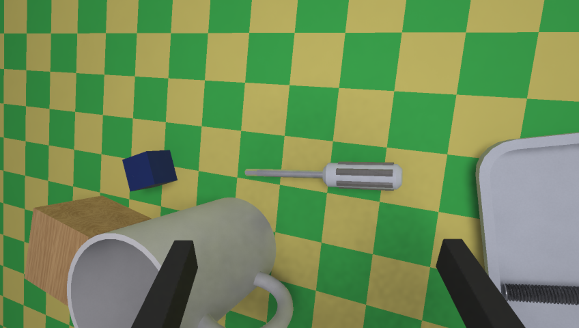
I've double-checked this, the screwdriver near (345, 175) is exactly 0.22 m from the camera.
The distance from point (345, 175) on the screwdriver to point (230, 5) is 0.156 m.
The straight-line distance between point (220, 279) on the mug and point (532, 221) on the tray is 0.179 m.
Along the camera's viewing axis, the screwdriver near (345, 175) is 0.22 m out.
